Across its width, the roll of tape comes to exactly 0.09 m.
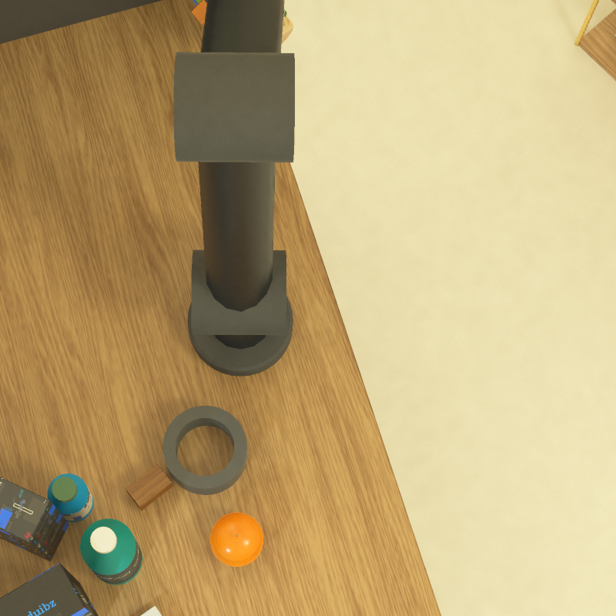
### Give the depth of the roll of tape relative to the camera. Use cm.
164

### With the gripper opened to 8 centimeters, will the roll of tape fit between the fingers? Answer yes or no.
No

